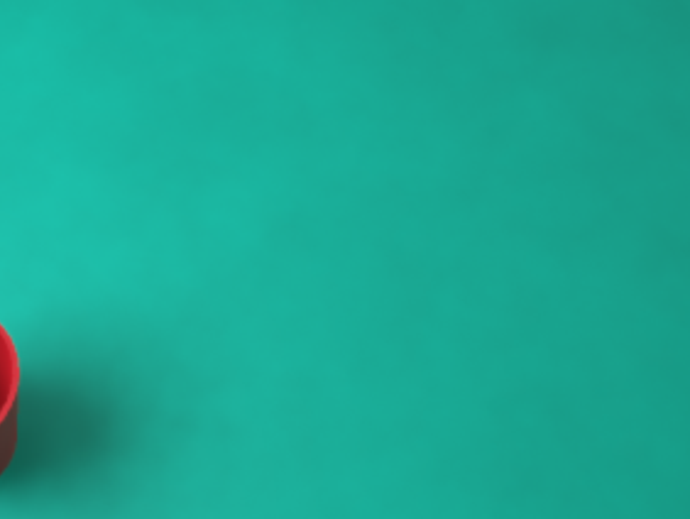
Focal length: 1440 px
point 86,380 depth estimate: 78.3 cm
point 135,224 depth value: 82.8 cm
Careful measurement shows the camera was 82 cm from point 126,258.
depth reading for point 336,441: 78.1 cm
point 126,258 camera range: 82 cm
